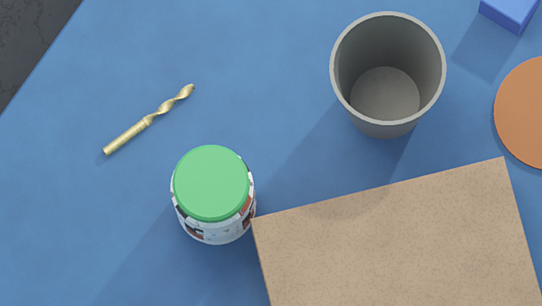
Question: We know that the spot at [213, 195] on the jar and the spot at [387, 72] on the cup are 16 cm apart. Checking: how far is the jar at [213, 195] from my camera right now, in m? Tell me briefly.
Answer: 1.47 m from the camera.

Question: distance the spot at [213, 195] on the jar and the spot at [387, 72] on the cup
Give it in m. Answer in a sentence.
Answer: It's 0.16 m, as stated.

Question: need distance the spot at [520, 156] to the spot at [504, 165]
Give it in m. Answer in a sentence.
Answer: It comes to 0.05 m.

